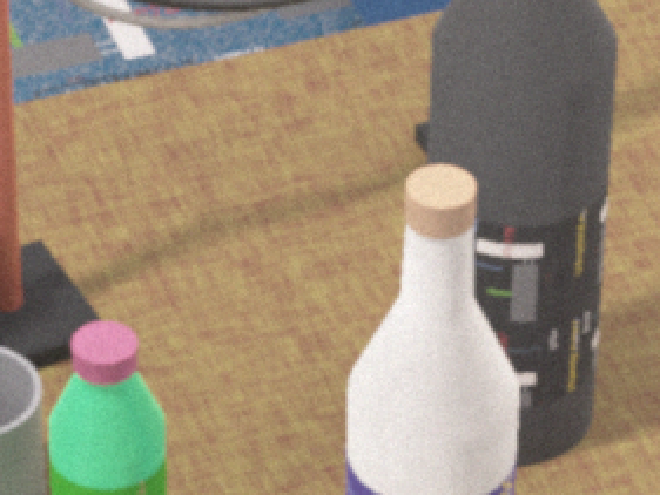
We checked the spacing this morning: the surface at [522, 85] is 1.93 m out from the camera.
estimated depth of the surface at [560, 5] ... 1.93 m.
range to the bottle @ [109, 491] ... 1.92 m.
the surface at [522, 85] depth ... 1.93 m.
